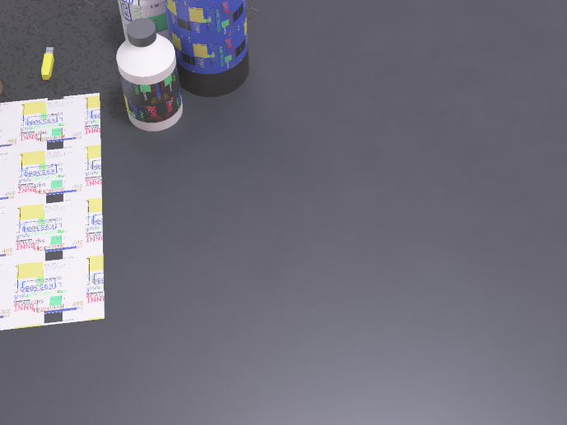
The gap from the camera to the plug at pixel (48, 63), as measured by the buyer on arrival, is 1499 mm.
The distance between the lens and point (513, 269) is 1315 mm.
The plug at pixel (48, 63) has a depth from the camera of 1499 mm.
